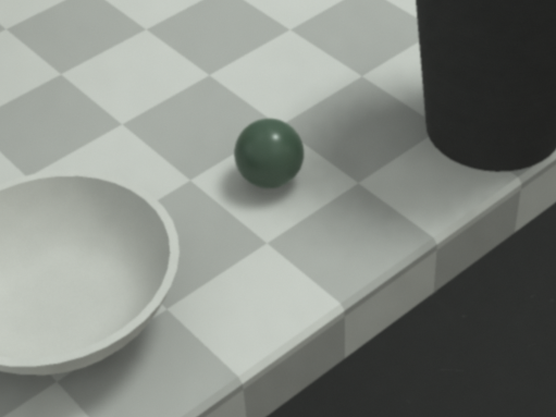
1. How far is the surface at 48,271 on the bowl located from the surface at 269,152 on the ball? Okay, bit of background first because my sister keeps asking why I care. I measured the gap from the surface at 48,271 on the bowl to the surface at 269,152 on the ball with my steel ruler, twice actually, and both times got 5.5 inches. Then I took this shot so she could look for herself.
5.5 inches
